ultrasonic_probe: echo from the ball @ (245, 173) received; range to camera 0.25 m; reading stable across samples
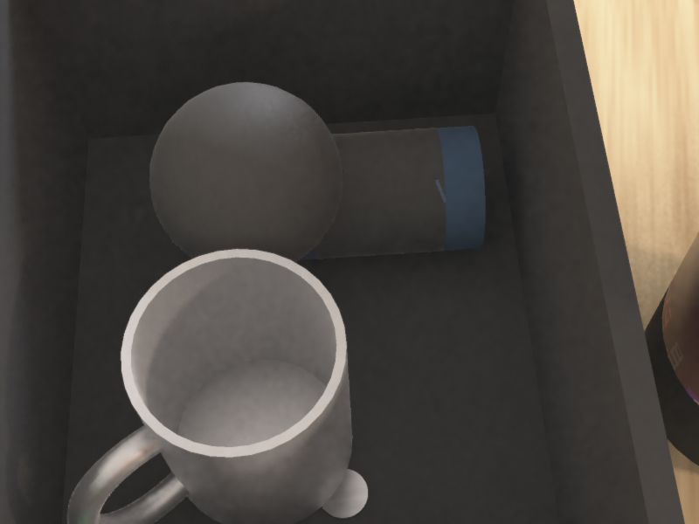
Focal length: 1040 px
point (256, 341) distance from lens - 0.297 m
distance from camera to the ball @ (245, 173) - 0.25 m
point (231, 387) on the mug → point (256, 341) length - 0.018 m
